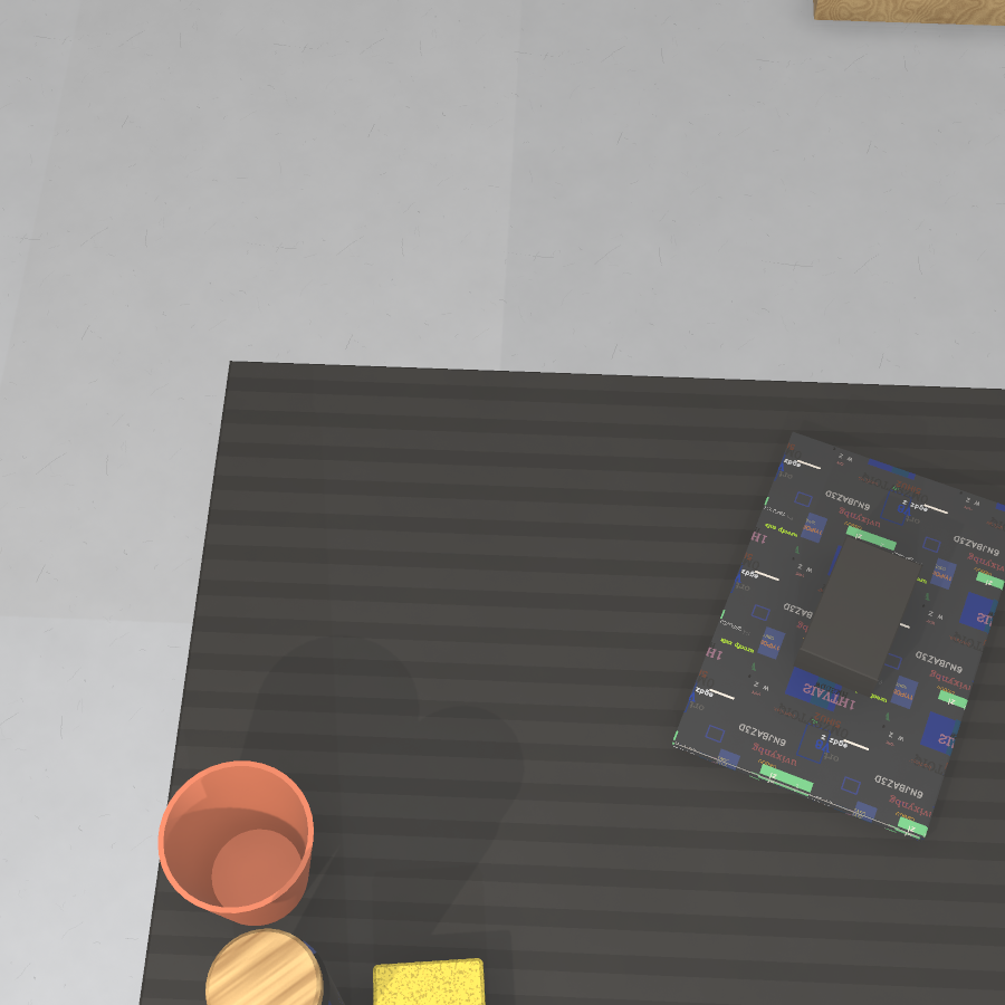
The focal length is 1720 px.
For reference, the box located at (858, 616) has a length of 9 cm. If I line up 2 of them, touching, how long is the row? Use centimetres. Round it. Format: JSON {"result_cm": 18}
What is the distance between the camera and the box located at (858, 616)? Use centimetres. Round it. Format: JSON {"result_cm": 106}
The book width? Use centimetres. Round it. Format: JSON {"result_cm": 16}
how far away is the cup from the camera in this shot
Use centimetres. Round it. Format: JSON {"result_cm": 104}
